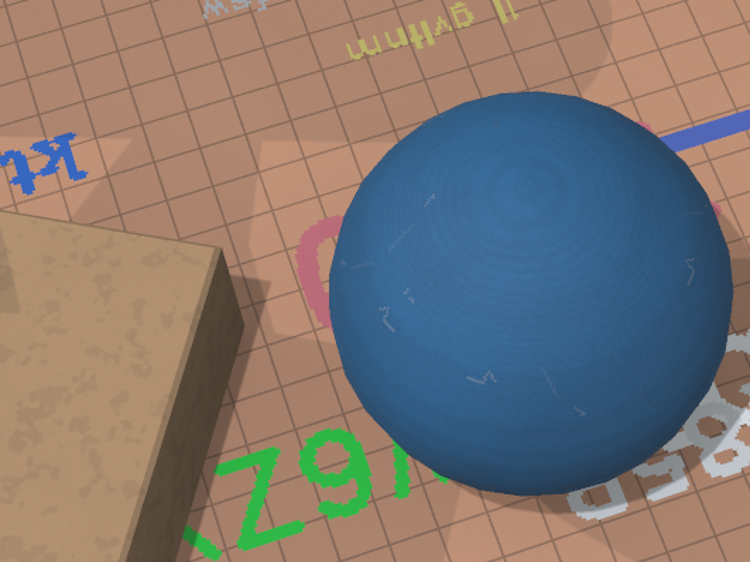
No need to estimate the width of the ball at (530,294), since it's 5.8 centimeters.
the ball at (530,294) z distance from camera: 32.1 centimeters
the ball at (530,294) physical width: 5.8 centimeters
